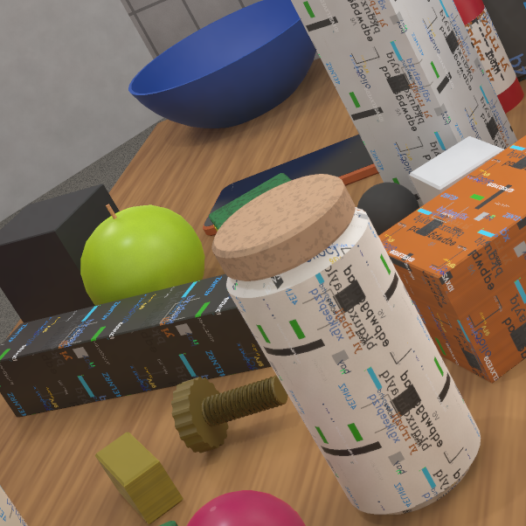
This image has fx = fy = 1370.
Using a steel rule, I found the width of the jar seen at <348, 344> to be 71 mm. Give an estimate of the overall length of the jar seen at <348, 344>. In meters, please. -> 0.168 meters
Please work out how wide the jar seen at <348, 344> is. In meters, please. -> 0.071 meters
